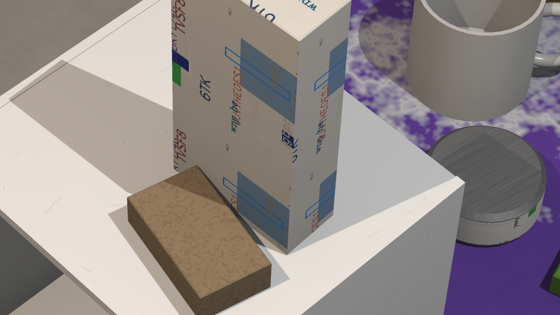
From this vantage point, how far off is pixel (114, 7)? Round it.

272 centimeters.

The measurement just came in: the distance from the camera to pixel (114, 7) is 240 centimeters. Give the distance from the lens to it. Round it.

240 centimeters.

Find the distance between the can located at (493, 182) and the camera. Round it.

124 centimeters.

